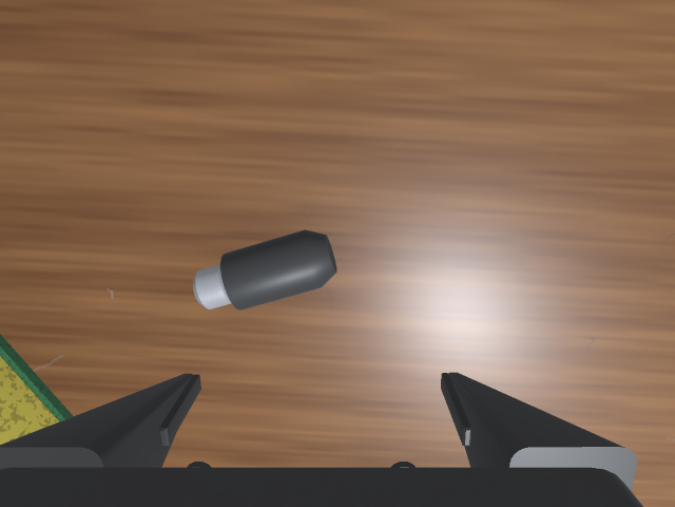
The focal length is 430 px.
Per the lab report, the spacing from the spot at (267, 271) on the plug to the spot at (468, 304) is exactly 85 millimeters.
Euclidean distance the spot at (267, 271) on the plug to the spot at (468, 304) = 85 millimeters.
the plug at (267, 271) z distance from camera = 152 millimeters.
